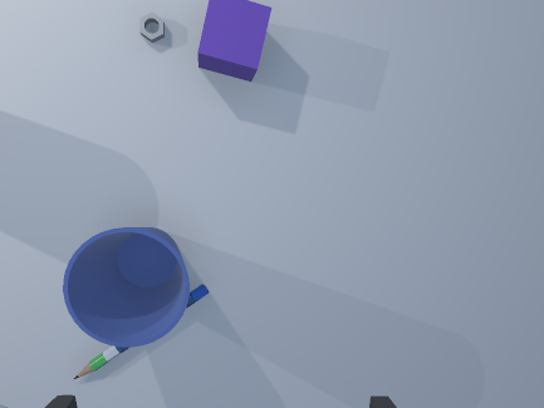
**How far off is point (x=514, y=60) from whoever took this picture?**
About 17.2 inches from the camera.

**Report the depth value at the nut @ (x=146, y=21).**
Looks like 14.8 inches.

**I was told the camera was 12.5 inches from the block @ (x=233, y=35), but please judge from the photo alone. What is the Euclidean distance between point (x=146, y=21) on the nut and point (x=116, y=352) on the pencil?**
Just about 11.4 inches.

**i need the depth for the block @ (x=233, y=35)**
I'd estimate 13.7 inches.

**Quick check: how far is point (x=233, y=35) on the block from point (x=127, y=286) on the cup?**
That's roughly 8.9 inches.

